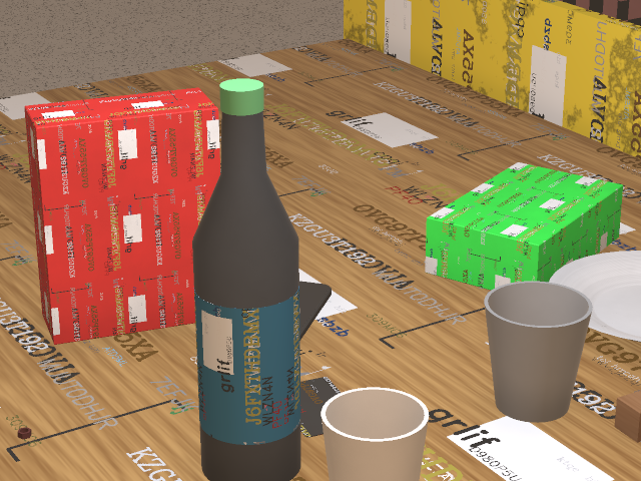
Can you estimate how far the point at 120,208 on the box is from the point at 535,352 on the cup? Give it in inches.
15.1 inches

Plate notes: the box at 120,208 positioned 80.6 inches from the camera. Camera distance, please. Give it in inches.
80.6 inches

